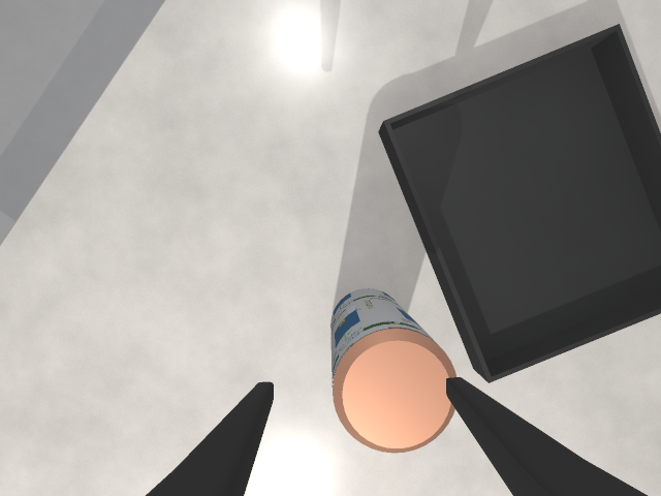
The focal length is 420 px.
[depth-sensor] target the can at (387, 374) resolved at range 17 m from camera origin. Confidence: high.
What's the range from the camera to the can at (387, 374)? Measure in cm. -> About 17 cm, going by the photo. Is 17 m a typo?
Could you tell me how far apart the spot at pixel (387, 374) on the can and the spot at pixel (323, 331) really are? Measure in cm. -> 13.8 cm
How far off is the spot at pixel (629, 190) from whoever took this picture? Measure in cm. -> 29.9 cm
